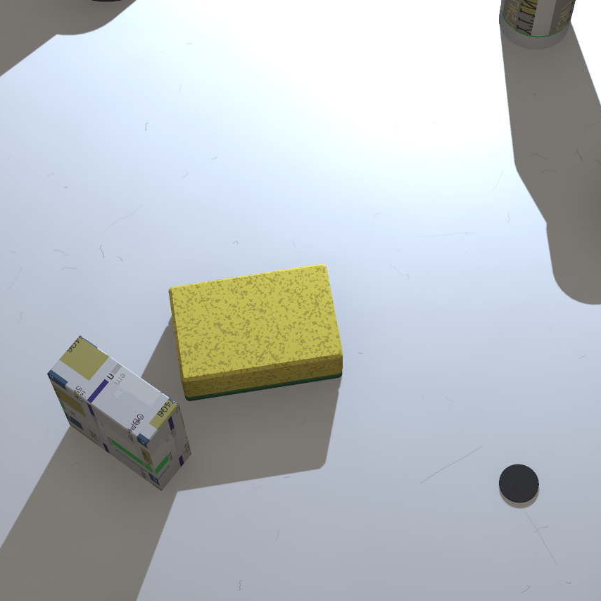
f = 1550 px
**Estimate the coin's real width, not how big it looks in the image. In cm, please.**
around 2.4 centimetres

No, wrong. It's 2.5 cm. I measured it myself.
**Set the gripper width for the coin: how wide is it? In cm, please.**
2.5 centimetres

